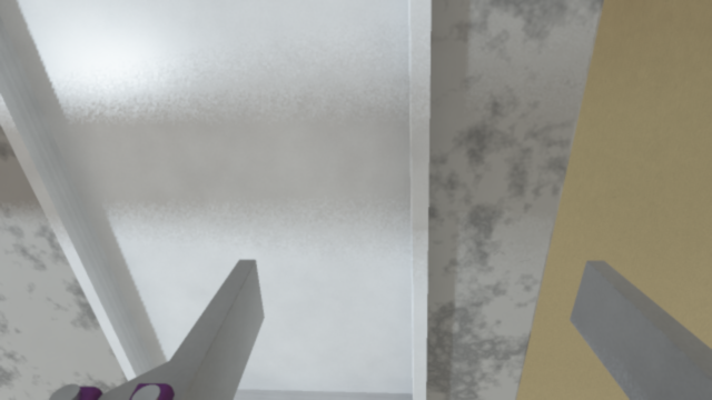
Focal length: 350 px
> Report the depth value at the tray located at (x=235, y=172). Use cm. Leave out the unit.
18
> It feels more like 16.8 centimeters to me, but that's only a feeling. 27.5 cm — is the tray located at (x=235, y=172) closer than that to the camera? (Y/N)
Y
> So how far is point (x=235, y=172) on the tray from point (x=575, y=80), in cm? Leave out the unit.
16.4
